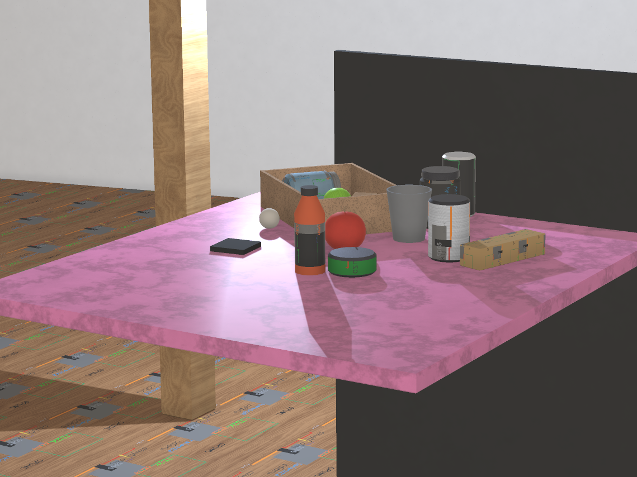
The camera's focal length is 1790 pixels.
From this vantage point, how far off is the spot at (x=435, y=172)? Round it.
The depth of the spot at (x=435, y=172) is 11 ft.

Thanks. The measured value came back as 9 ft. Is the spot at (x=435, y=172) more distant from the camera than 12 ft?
nope

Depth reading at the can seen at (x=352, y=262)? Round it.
The distance from the camera to the can seen at (x=352, y=262) is 8 ft.

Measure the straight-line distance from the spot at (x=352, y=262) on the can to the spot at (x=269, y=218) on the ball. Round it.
A string stretched from the spot at (x=352, y=262) on the can to the spot at (x=269, y=218) on the ball would measure 1 ft.

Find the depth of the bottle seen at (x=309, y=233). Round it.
The bottle seen at (x=309, y=233) sits 8 ft from the camera.

